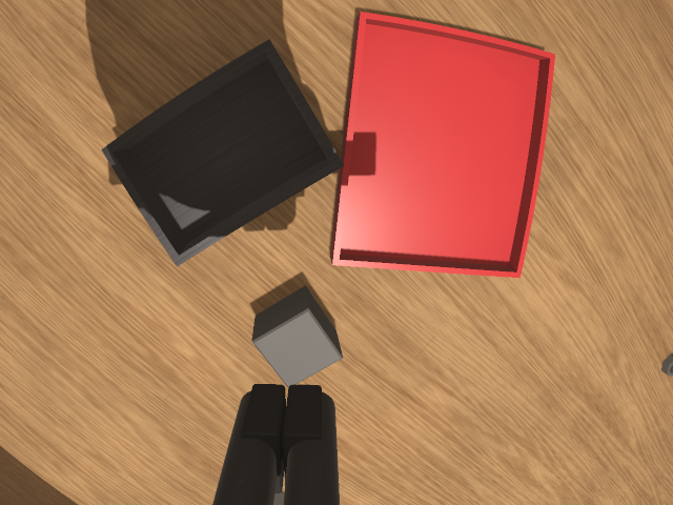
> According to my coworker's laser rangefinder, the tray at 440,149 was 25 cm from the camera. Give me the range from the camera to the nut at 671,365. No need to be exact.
~32 cm
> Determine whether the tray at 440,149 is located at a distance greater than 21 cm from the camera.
Yes
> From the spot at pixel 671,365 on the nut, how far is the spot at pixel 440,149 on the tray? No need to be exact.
~29 cm
